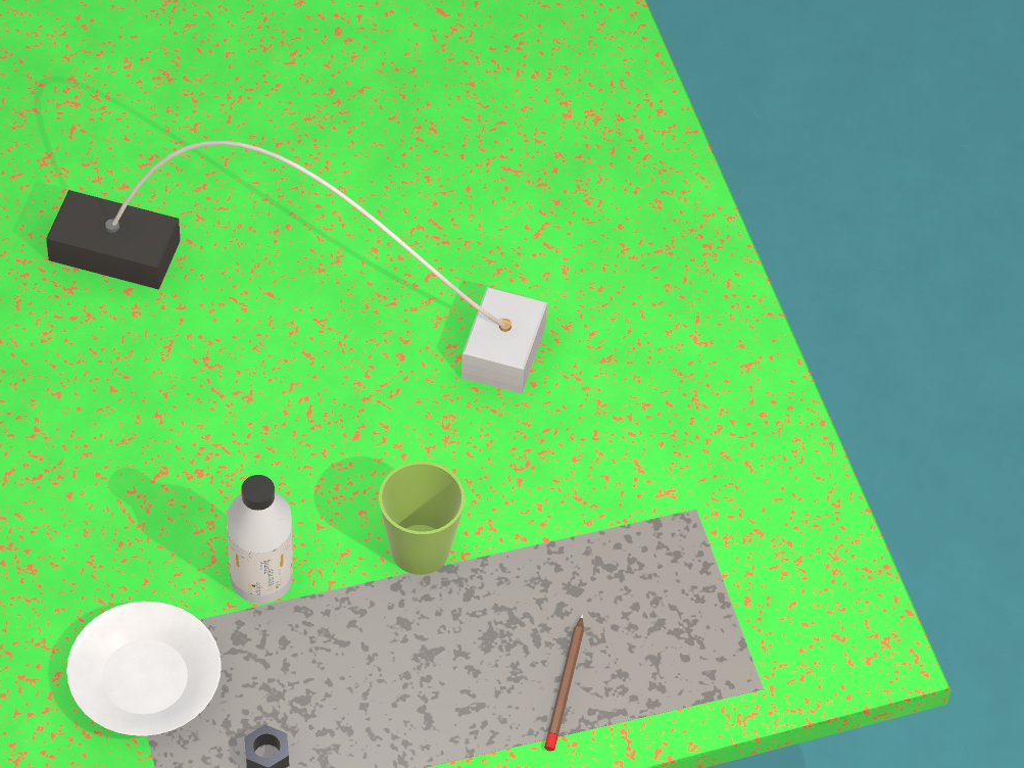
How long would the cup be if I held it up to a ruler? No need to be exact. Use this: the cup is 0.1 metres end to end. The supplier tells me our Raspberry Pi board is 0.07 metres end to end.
0.1 metres
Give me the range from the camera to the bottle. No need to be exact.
3 metres
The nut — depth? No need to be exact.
3 metres
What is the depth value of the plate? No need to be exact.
3 metres
